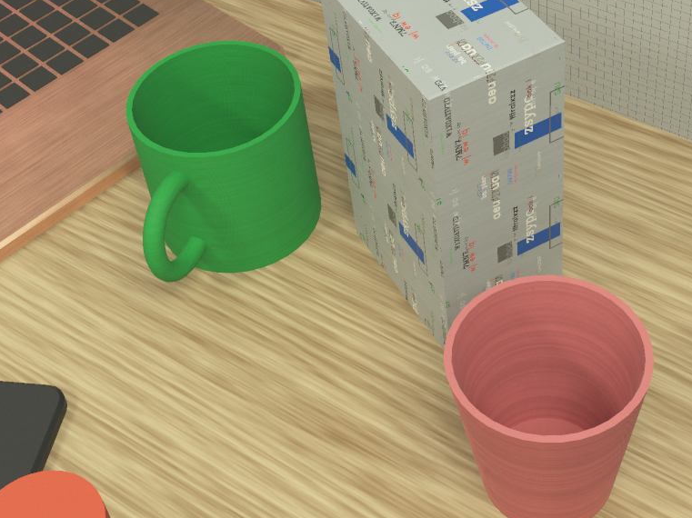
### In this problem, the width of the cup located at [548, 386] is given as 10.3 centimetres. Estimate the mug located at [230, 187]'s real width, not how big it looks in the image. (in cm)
The width across the mug located at [230, 187] works out to 11.4 centimetres.

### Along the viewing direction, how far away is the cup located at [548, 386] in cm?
The z-distance from the camera to the cup located at [548, 386] is 75.8 centimetres.

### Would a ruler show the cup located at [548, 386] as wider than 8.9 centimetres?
Yes.

